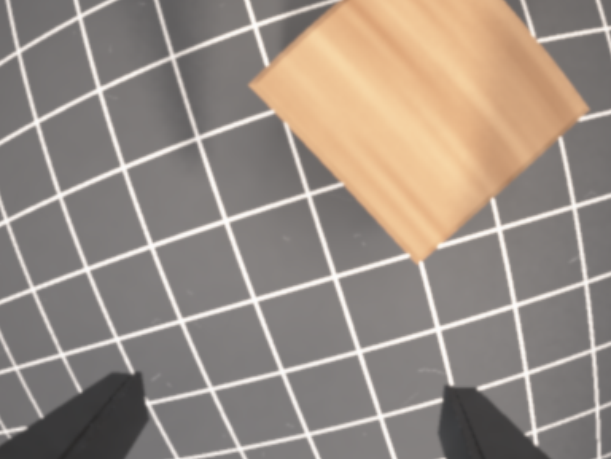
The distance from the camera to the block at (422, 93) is 9.2cm.
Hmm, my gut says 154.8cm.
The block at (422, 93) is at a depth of 9.2cm.
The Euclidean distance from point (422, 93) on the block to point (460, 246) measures 6.9cm.
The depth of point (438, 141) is 9.3cm.
